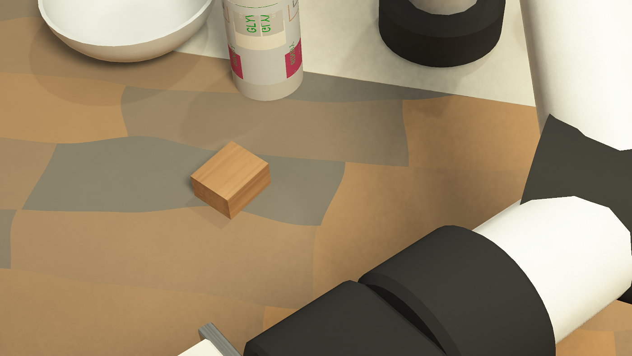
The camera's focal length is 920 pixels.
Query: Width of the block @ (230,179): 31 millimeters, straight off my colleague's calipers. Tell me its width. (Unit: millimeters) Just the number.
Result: 31
